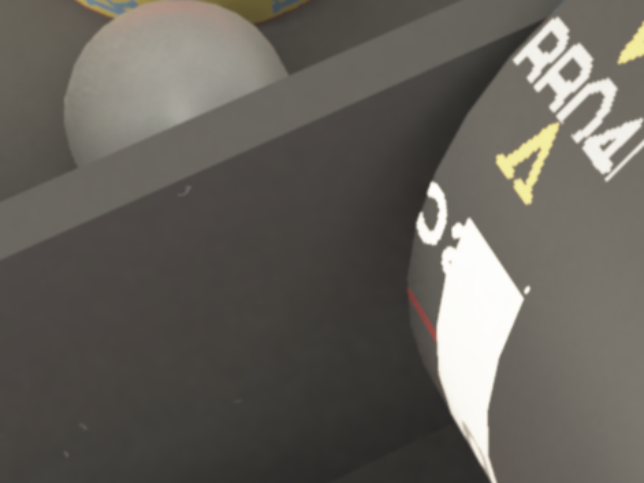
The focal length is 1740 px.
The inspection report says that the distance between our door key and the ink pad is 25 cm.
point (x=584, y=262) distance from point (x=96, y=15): 22 cm.
